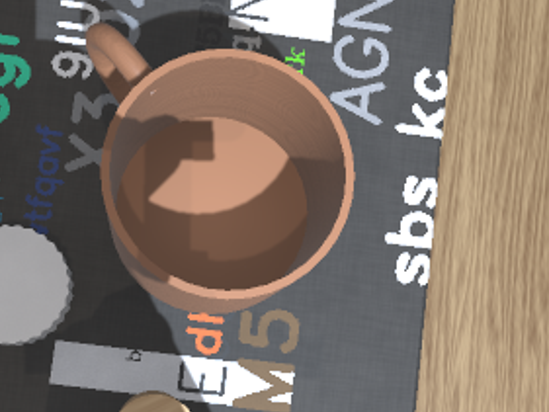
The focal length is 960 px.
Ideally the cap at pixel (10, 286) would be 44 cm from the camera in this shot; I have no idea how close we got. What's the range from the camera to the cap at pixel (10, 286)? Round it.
38 cm from the camera.
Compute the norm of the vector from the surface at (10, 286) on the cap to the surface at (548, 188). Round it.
Around 89 cm.
